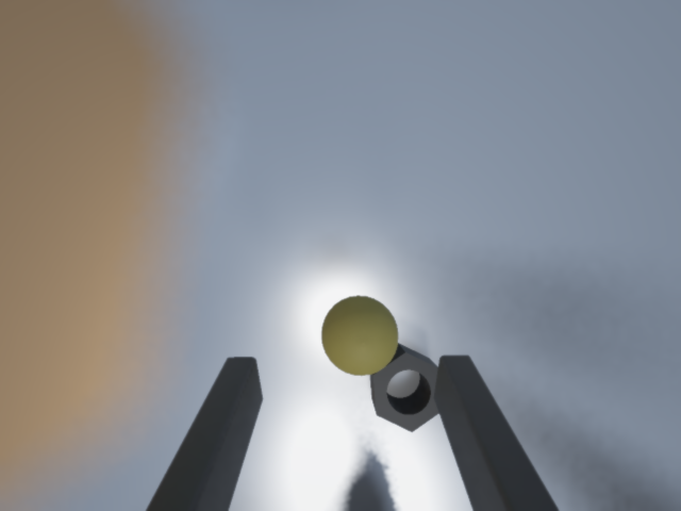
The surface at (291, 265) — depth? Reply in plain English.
Around 17.8 cm.

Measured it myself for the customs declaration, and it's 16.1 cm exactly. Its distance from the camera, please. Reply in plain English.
It's 16.1 cm away.

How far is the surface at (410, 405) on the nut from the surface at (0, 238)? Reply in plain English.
Straight line: 24.5 cm.

